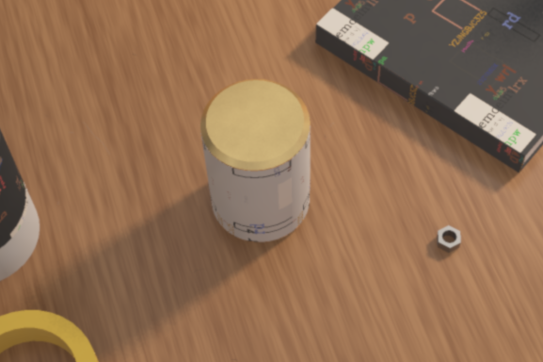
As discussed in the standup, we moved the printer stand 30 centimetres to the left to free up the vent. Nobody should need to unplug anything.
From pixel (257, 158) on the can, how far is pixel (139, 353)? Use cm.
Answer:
17 centimetres
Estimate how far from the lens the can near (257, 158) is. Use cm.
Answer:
70 centimetres
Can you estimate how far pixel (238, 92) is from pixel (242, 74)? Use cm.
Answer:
15 centimetres
